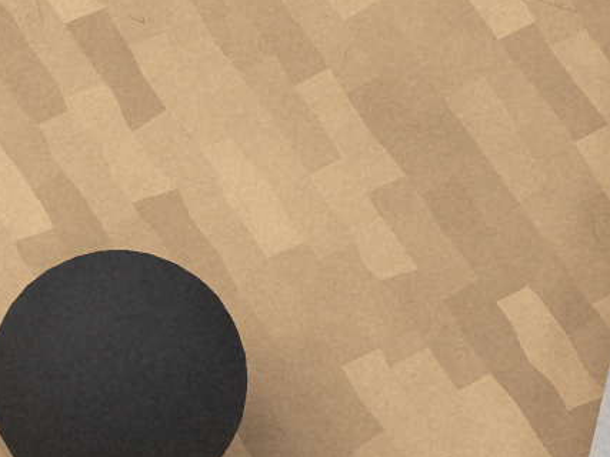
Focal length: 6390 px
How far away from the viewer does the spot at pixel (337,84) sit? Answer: 4.8 ft.
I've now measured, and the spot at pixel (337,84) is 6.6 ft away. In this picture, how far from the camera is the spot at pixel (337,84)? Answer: 6.6 ft.
